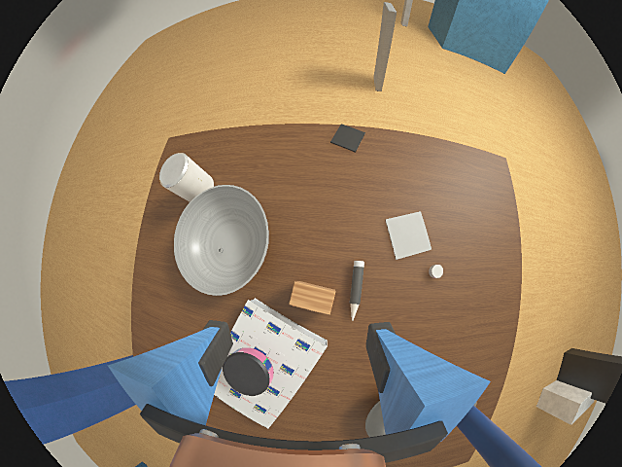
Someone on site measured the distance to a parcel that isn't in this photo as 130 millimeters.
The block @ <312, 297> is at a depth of 311 millimeters.
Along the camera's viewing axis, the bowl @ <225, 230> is 402 millimeters out.
